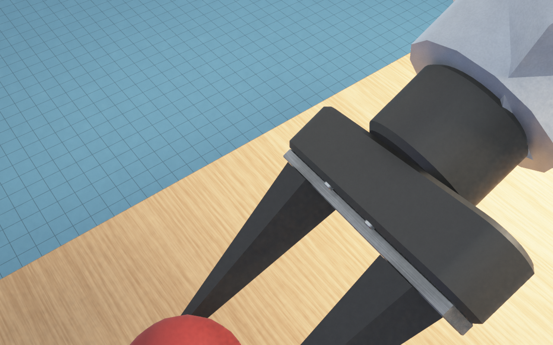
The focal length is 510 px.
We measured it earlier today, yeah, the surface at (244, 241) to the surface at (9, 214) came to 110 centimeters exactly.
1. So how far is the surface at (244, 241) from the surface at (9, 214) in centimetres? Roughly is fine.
110 centimeters, as you mentioned.
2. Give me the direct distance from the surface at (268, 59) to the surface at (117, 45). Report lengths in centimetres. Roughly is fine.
Straight line: 47 centimeters.
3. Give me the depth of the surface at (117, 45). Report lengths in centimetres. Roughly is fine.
158 centimeters.
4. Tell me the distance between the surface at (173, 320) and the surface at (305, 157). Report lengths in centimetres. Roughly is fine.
It comes to 10 centimeters.
